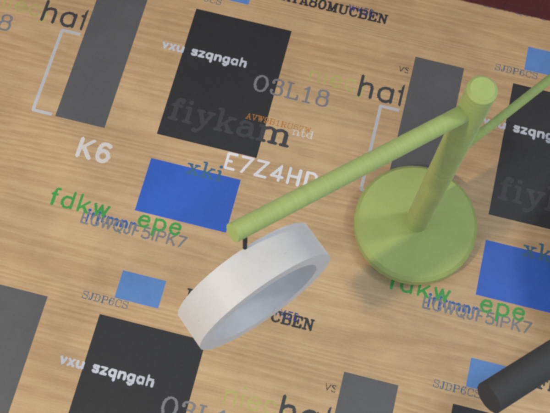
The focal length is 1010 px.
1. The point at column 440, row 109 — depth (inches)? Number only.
34.6
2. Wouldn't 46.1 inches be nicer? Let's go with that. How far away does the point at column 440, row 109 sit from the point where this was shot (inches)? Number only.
34.6
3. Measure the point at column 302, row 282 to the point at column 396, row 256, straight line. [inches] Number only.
7.4
